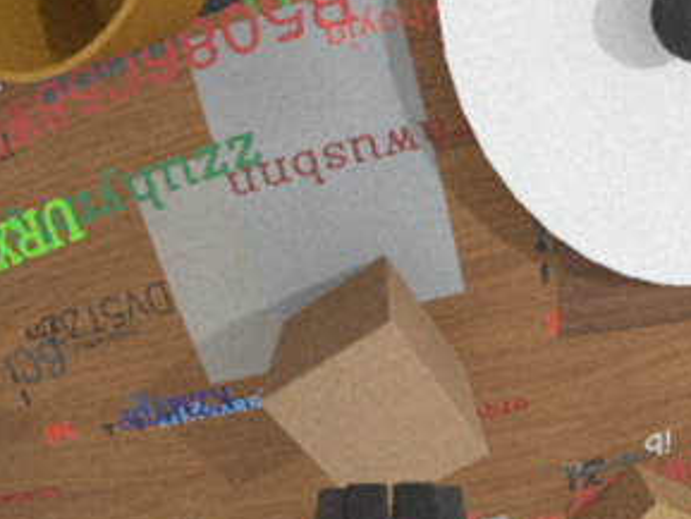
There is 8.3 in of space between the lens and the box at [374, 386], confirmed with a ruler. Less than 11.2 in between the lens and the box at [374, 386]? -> yes
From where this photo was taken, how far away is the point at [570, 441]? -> 12.1 in
